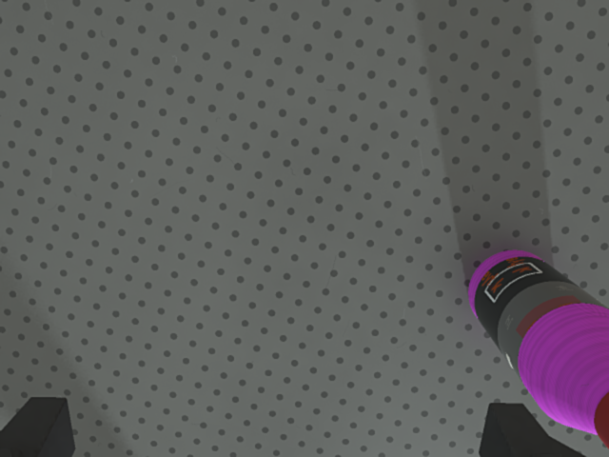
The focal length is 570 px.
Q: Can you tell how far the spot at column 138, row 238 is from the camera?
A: 35.6 cm
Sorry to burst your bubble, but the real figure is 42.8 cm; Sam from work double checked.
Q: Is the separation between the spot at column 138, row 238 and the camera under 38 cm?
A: no
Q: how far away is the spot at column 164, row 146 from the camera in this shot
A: 41.2 cm
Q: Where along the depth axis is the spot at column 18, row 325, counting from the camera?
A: 44.7 cm
